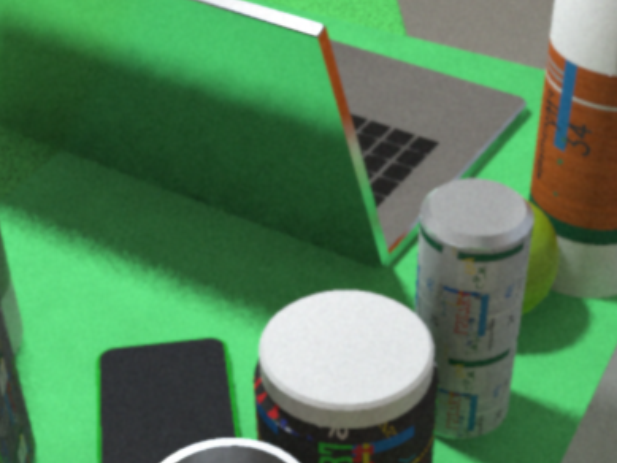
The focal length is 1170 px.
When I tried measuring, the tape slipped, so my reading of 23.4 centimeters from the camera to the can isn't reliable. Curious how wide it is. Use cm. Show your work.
Depth ≈ 56.7 cm
Opposite edges: (415, 302), (519, 314)
Apparent span = sqrt((519 - 415)^2 + (314 - 302)^2) = 105 px
True span = depth * apparent span / focal length = 56.7 * 105 / 1170 = 5.1 cm
